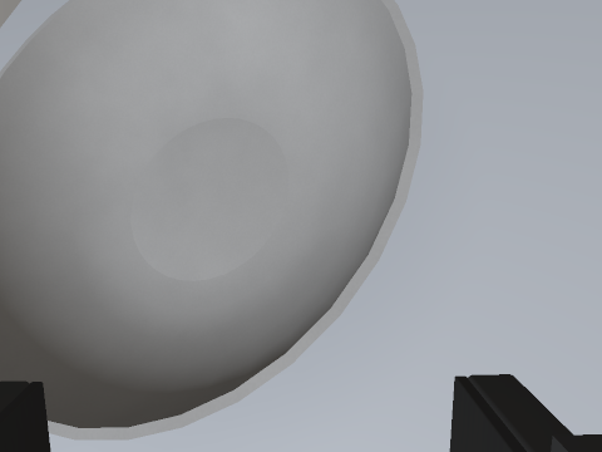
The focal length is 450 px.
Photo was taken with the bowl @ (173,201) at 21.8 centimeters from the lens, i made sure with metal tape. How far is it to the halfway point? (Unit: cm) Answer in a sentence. That comes to 10.9 centimeters.
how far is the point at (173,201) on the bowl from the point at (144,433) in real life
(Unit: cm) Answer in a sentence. It comes to 11.9 centimeters.
